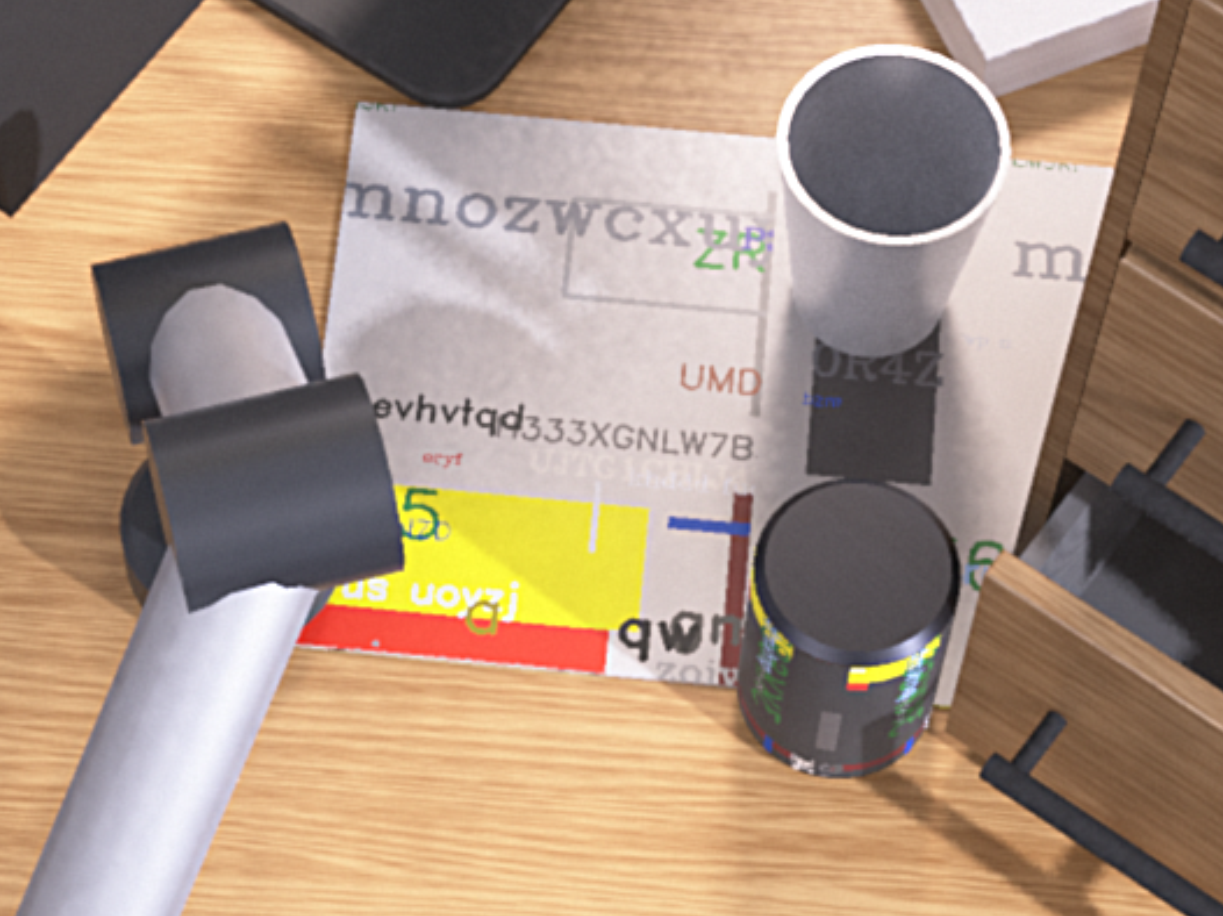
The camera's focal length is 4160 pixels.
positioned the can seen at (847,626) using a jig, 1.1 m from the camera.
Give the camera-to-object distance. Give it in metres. 1.1
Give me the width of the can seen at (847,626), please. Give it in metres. 0.05
